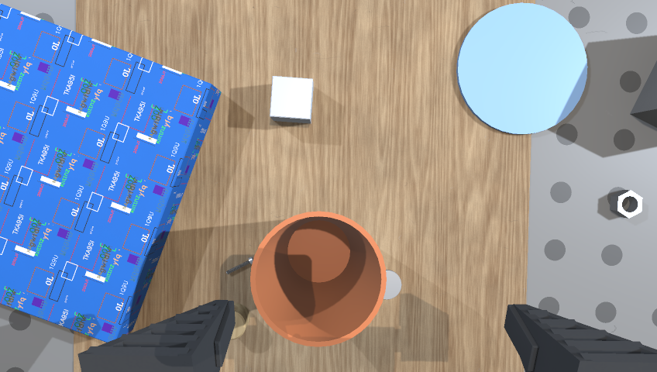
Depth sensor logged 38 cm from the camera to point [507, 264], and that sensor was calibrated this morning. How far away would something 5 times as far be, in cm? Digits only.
190
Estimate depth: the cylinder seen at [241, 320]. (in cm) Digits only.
35.3
